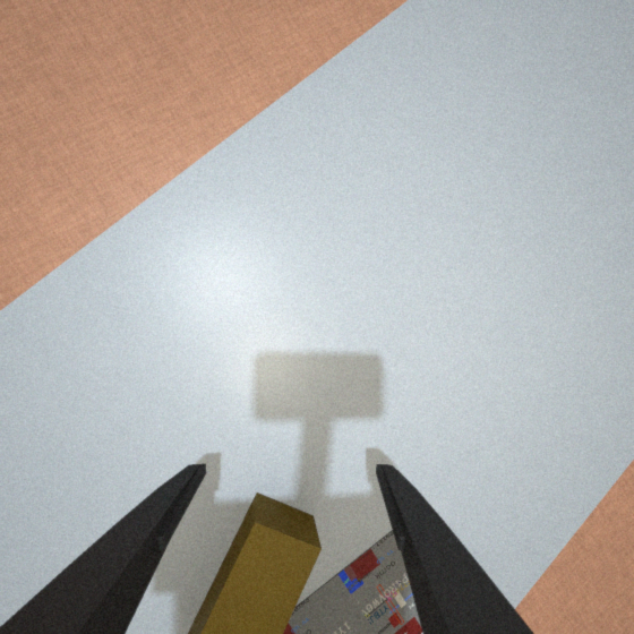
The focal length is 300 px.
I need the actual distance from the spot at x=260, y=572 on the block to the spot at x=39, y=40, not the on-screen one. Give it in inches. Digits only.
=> 9.9
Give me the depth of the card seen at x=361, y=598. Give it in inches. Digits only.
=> 6
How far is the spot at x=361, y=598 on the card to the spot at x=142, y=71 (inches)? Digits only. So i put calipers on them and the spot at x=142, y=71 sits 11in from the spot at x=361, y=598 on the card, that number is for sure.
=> 11
